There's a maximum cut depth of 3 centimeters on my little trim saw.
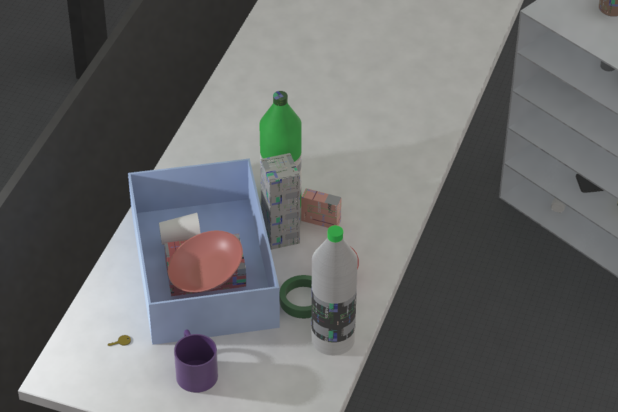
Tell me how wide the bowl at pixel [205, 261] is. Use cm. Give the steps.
Depth ~ 350.5 cm
Opposite edges: (170, 279), (240, 244)
Apparent span = sqrt((240 - 170)**2 + (279 - 244)**2) = 78 px
Focal length ~ 1730 px
Real span = depth * apparent span / focal length = 350.5 * 78 / 1730 = 15.8 cm
